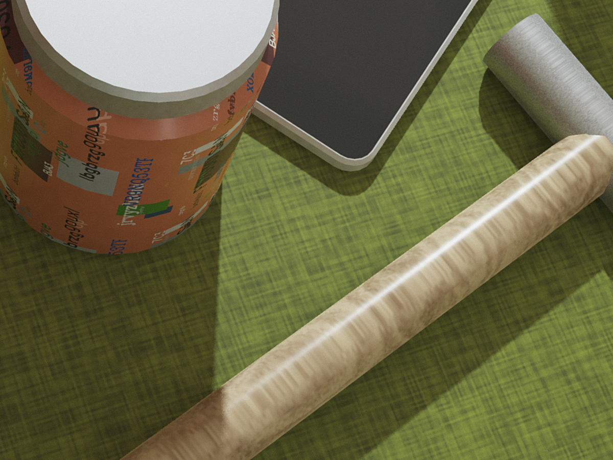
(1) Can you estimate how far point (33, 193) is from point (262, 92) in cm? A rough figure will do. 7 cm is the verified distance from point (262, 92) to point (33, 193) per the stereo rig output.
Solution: 7 cm
